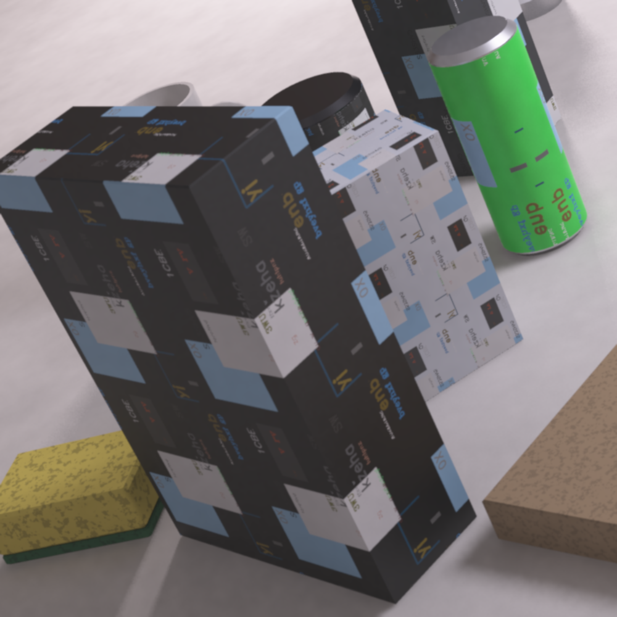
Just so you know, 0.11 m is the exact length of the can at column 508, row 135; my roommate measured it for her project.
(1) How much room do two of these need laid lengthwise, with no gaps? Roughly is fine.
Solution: 0.22 m
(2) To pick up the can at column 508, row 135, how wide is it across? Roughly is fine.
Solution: roughly 0.04 m
